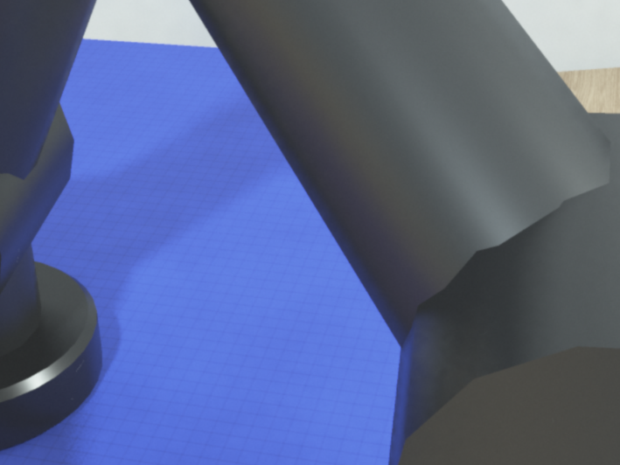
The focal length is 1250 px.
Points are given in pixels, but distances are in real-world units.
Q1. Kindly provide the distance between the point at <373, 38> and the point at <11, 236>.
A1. 26.2 cm

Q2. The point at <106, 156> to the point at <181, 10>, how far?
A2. 213.4 cm

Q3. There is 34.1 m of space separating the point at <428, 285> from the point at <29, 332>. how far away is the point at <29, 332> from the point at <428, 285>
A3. About 34.1 cm, going by the photo. Is 34.1 m a typo?

